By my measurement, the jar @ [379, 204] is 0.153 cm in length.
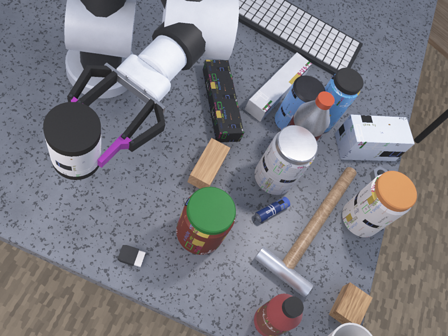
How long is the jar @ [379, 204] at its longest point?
Roughly 0.153 m. The 0.153 cm figure must have the wrong number or unit.
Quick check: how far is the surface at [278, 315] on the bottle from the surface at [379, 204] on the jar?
0.265 m.
